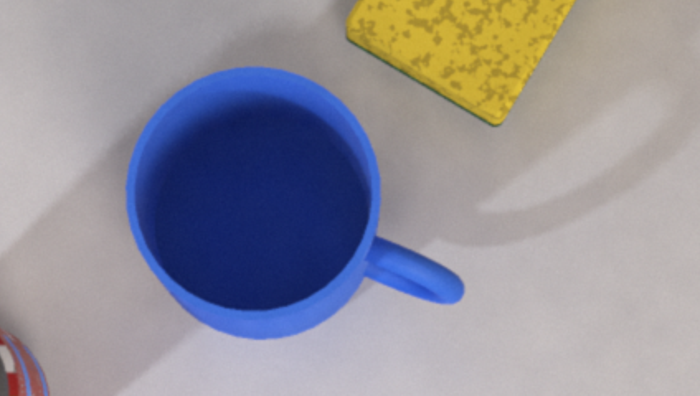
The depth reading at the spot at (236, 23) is 102.3 centimeters.
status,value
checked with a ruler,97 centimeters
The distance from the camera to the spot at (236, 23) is 97 centimeters.
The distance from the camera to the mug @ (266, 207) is 95.8 centimeters.
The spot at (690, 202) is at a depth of 96.3 centimeters.
